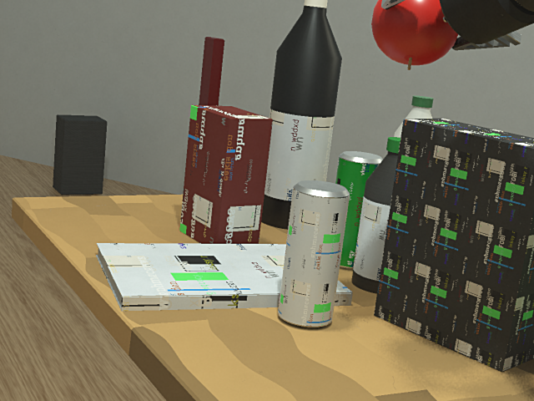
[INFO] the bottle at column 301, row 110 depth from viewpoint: 107.6 cm
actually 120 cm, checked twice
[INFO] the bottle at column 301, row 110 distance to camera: 120 cm
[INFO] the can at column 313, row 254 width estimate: 5.6 cm
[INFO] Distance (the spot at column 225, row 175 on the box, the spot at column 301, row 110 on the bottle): 19.8 cm
